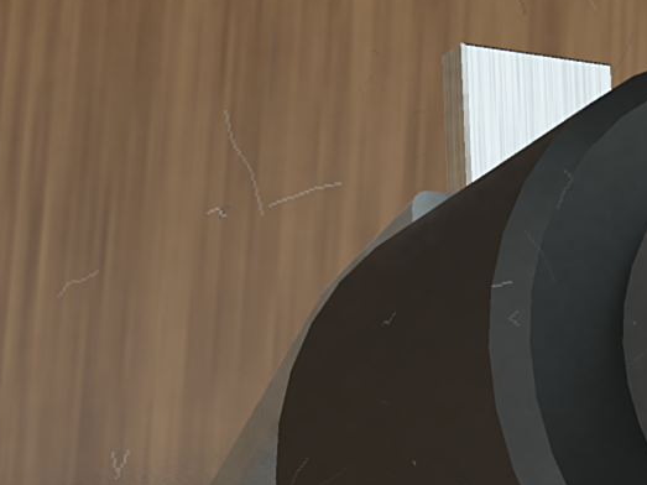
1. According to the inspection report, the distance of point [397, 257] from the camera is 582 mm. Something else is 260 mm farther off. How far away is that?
842 mm
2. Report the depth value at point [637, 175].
557 mm
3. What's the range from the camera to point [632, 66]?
905 mm
